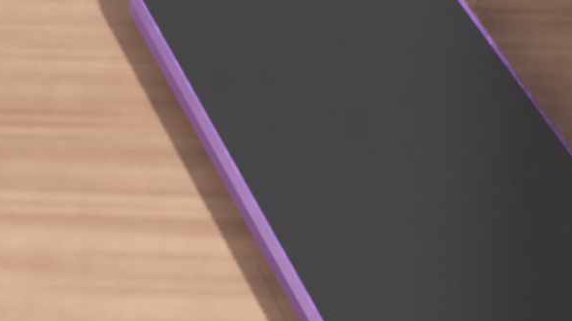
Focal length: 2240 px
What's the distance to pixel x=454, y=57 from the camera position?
The camera is 482 mm from pixel x=454, y=57.
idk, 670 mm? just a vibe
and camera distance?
The depth is 482 mm.
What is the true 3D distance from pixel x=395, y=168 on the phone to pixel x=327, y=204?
17 mm or so.
